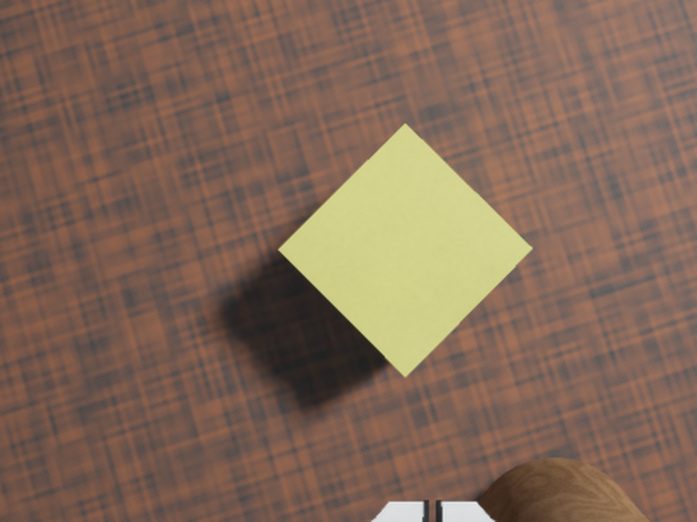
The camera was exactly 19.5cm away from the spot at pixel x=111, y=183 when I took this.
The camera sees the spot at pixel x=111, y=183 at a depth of 19.5cm.
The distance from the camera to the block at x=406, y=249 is 14.4cm.
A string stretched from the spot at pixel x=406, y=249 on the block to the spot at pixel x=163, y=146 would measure 8.9cm.
